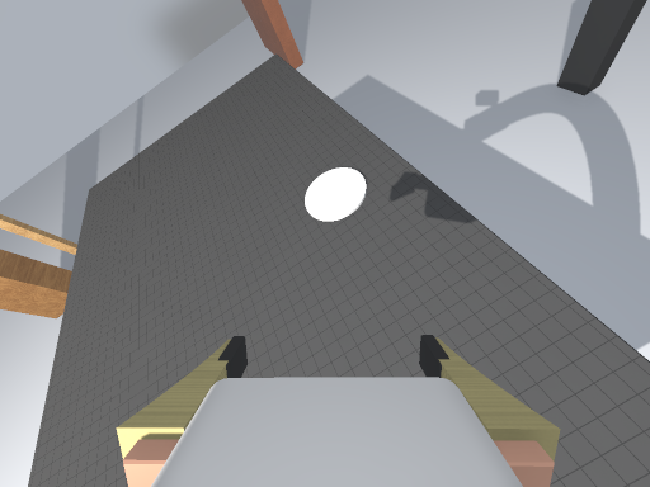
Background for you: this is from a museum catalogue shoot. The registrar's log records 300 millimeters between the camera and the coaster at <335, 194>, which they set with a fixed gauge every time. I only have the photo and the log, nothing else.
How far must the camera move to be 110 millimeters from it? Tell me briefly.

That would be 190 millimeters.

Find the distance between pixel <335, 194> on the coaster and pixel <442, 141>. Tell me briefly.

I get 941 millimeters.

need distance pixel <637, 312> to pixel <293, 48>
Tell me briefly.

It comes to 2095 millimeters.

